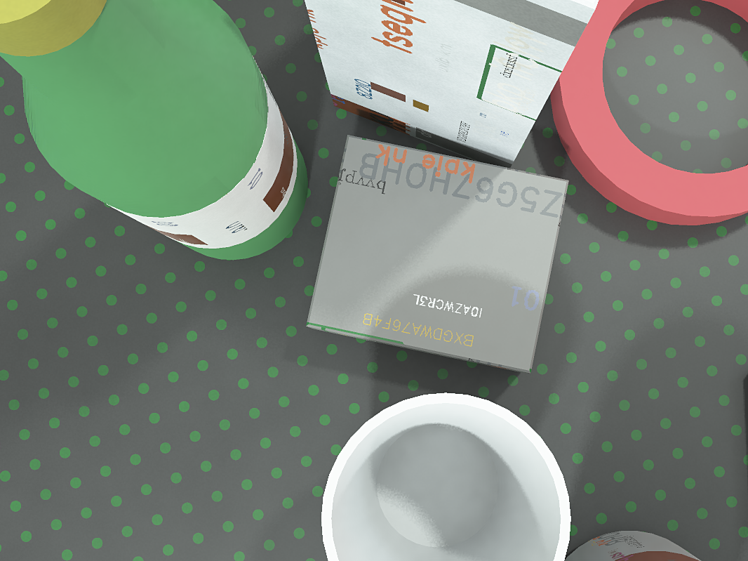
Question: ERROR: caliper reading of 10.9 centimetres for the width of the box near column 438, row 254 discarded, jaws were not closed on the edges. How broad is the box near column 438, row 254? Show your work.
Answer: Distance from the camera ≈ 36.2 cm
Edges: (326, 231), (549, 277)
Size in pixels = √((549 − 326)² + (277 − 231)²) = 228 px
Focal length ≈ 1000 px
Real size = distance from the camera × size in pixels ÷ focal length = 36.2 × 228 ÷ 1000 = 8.3 cm
